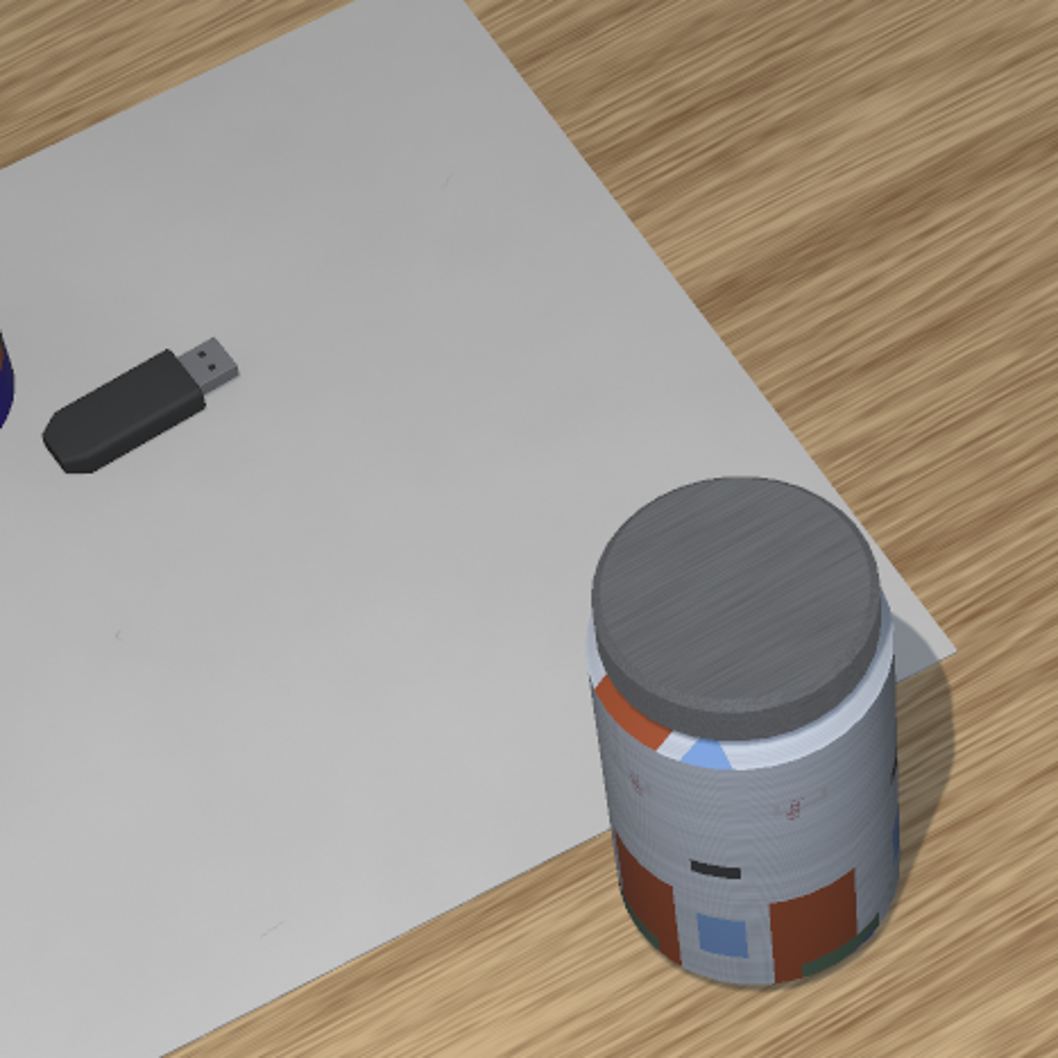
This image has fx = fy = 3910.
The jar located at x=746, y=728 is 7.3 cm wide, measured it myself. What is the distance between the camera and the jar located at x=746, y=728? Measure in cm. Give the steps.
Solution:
Physical span ≈ 7.3 cm (as stated)
Edge pixels: (601, 751), (895, 709)
Span in pixels = √((895 − 601)² + (751 − 709)²) = 297 px
Depth = focal length × physical span / span in pixels = 3910 × 7.3 / 297 = 96.1 cm
